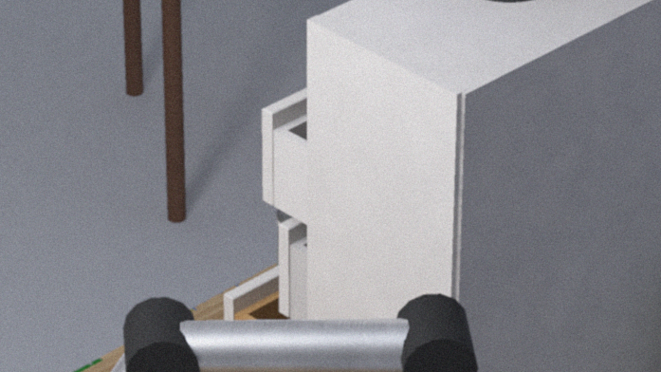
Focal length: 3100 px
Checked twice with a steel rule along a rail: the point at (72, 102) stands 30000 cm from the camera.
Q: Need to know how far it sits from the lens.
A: I think there's been a mix-up: it looks like 488 cm, not 30000 cm.
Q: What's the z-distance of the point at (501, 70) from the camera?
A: 245 cm
